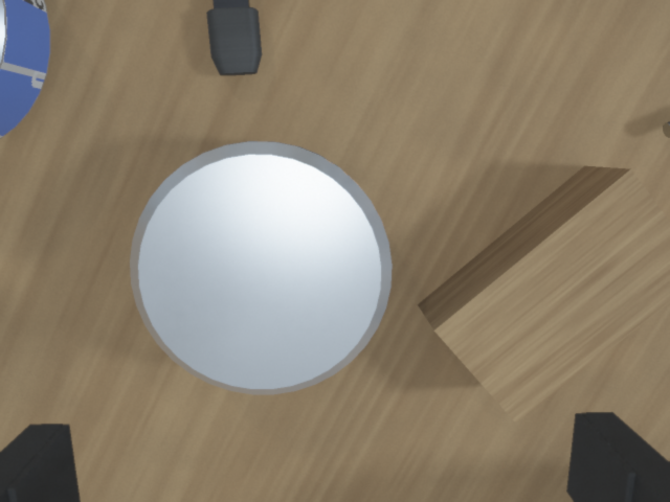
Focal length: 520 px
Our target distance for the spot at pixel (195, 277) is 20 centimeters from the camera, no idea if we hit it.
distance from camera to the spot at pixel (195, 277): 16.4 centimeters
